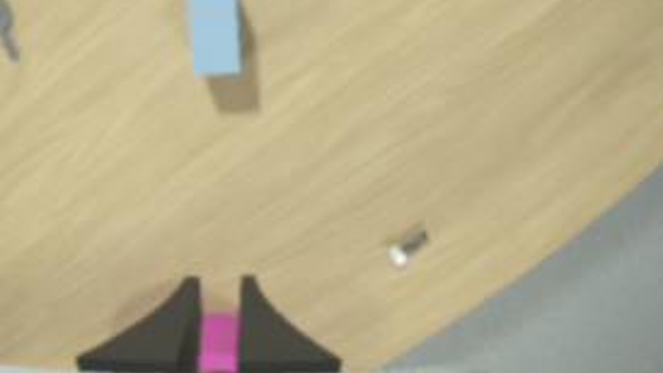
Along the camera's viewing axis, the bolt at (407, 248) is 37.2 centimeters out.
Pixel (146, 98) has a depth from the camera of 30.8 centimeters.
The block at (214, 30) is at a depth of 26.6 centimeters.
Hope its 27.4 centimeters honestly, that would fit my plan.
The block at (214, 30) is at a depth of 26.6 centimeters.
